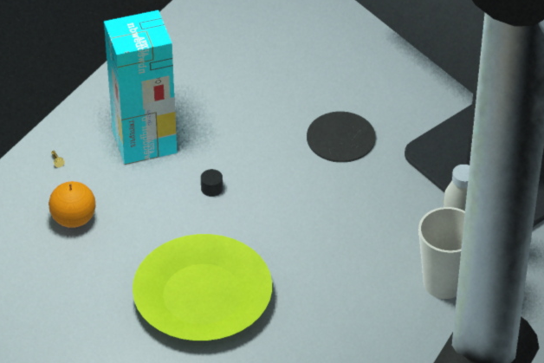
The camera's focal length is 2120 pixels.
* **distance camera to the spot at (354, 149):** 2.94 metres.
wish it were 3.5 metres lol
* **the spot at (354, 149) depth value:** 2.94 metres.
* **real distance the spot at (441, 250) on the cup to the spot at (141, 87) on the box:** 0.47 metres.
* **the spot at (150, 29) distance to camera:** 2.8 metres.
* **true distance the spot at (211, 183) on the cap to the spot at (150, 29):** 0.23 metres.
